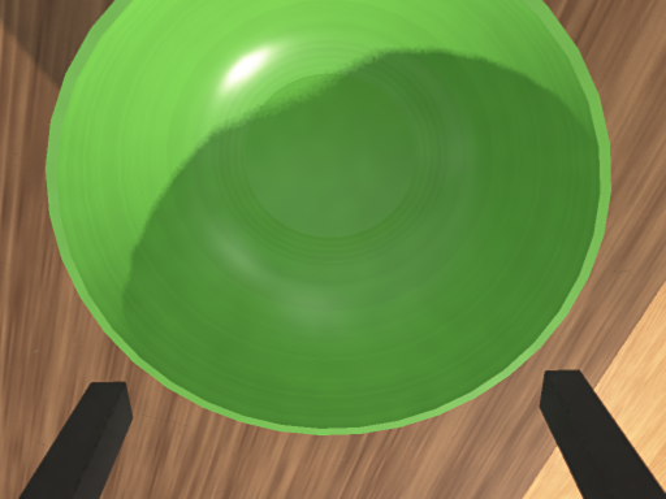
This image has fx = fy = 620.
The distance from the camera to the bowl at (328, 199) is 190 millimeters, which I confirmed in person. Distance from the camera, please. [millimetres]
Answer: 190 millimeters
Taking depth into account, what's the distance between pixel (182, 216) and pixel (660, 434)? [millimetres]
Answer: approximately 917 millimeters
